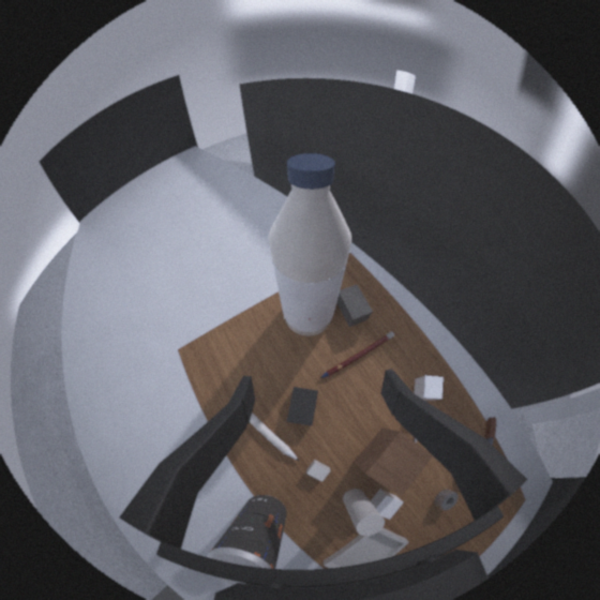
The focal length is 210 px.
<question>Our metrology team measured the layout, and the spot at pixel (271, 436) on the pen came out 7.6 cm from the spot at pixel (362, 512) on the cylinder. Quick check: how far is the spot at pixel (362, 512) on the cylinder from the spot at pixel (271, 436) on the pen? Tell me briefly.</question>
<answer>7.6 cm, going by the figure you gave.</answer>
